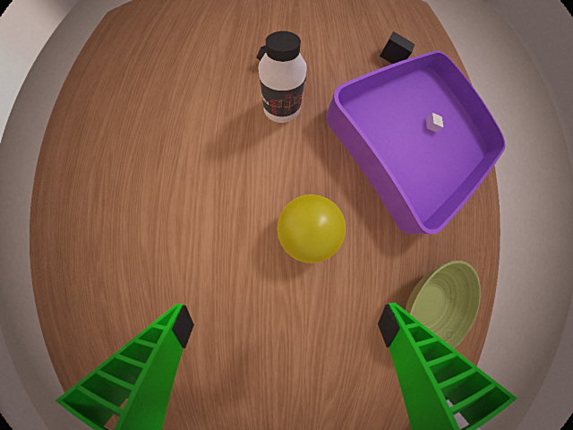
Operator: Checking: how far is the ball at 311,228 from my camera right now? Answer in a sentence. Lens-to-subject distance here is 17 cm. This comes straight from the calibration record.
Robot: You said it's 17 cm.
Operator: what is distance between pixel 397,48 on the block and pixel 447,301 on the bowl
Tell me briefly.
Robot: Straight line: 37 cm.
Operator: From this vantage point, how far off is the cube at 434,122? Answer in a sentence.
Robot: The depth is 23 cm.
